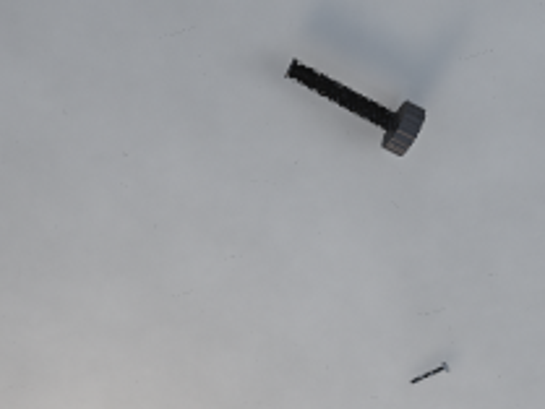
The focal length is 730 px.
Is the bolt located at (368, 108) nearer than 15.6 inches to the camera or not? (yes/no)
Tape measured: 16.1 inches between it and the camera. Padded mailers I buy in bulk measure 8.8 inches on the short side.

No.

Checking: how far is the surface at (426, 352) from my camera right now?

19.2 inches.

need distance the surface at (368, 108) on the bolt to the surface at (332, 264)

4.4 inches.

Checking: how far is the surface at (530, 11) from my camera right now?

15.8 inches.

